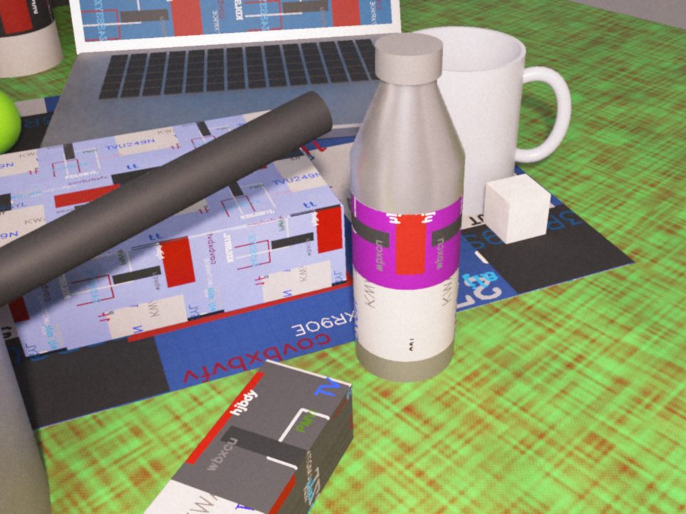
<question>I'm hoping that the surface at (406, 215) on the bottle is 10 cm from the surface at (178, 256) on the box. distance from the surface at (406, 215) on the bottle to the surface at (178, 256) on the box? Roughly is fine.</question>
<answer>15 cm.</answer>
